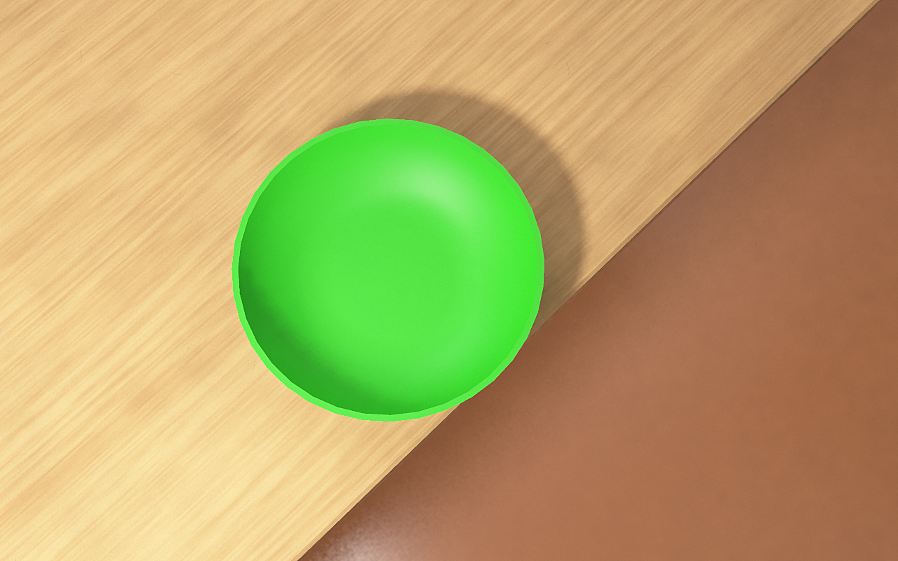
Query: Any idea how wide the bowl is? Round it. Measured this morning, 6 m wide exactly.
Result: I think there's been a mix-up: it looks like 6 inches, not 6 m.
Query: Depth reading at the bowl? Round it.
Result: 18 inches
